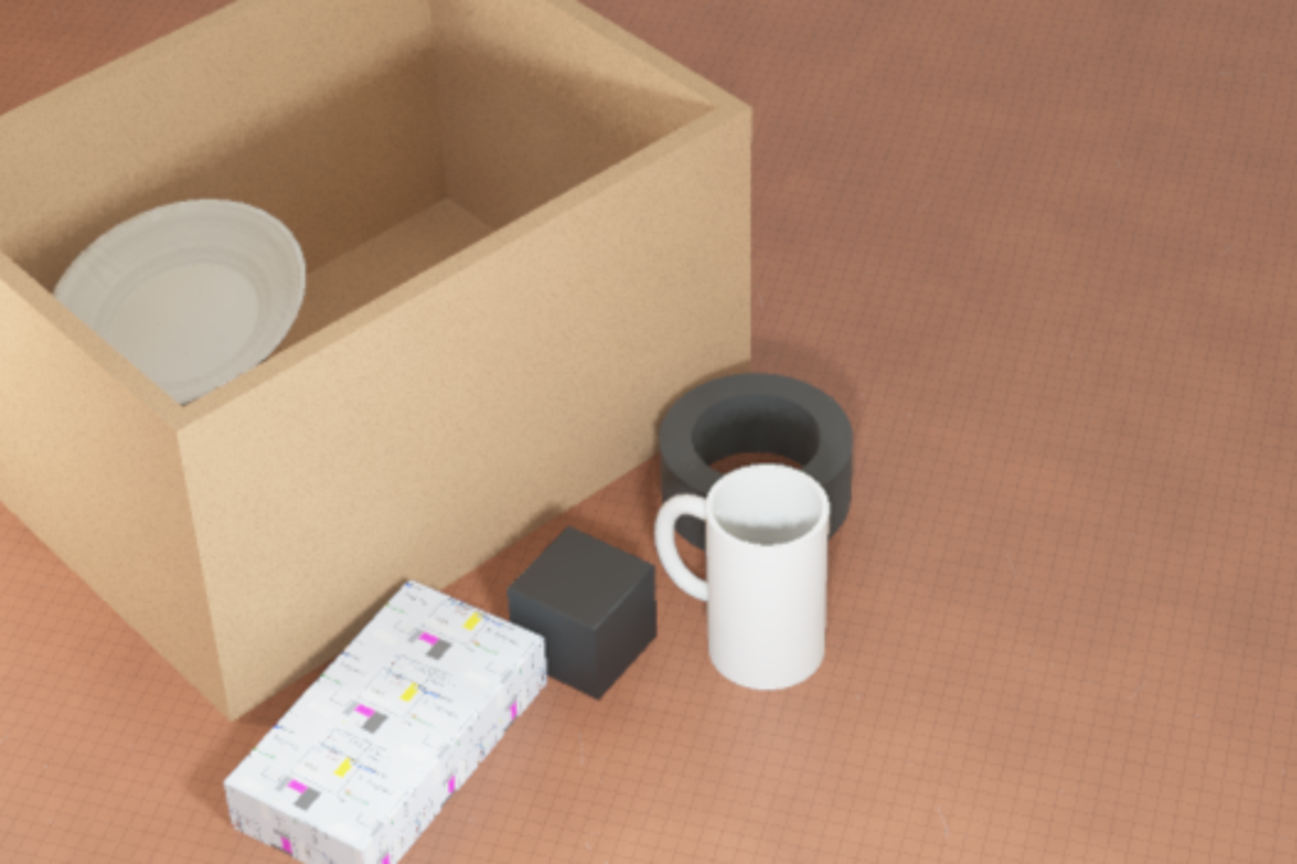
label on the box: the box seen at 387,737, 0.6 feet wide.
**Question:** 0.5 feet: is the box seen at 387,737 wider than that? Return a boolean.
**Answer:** true

